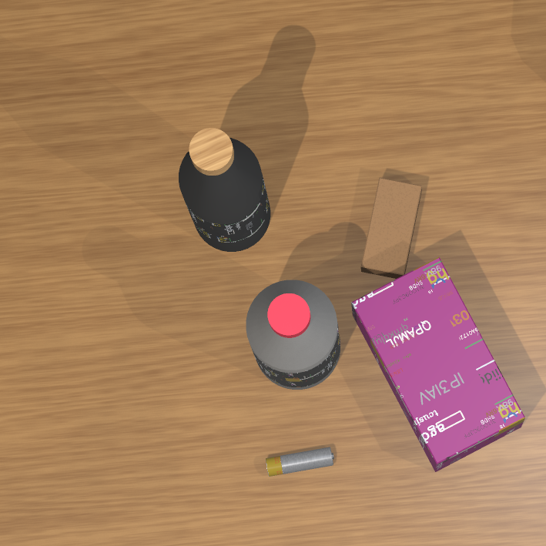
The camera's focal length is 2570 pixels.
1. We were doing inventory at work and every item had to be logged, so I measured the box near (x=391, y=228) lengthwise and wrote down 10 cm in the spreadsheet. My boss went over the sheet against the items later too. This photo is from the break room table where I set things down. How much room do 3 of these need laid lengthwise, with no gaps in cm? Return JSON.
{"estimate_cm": 30}
